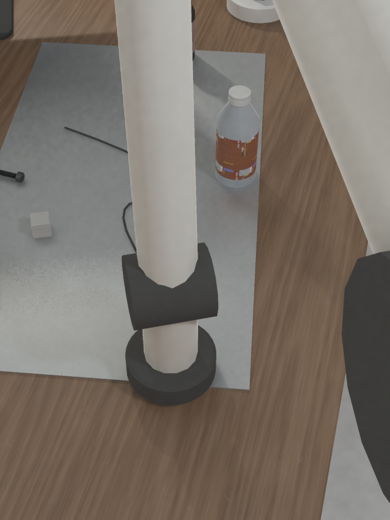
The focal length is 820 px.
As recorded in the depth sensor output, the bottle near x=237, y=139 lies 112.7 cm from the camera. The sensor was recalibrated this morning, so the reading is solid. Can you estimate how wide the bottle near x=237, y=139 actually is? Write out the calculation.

Depth ~ 112.7 cm (from the question)
Edges: (216, 135), (258, 137)
Size in pixels = sqrt((258 - 216)**2 + (137 - 135)**2) = 42 px
Actual size = depth * size in pixels / focal length = 112.7 * 42 / 820 = 5.8 cm
